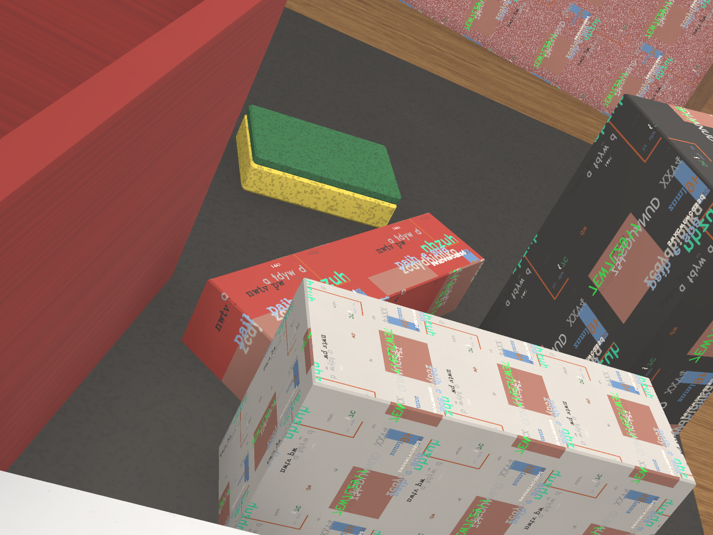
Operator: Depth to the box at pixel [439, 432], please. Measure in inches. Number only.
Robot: 15.8
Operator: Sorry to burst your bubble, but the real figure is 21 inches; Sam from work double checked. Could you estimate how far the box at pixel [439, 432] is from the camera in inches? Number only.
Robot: 21
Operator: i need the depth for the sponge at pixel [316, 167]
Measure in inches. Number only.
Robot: 34.4
